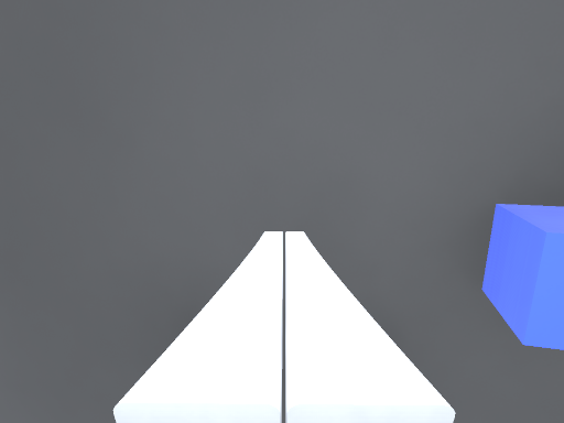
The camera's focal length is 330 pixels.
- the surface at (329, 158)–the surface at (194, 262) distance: 3 inches
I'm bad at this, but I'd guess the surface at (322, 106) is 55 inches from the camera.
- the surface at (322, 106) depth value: 4.6 inches
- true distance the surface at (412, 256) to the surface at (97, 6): 6.1 inches
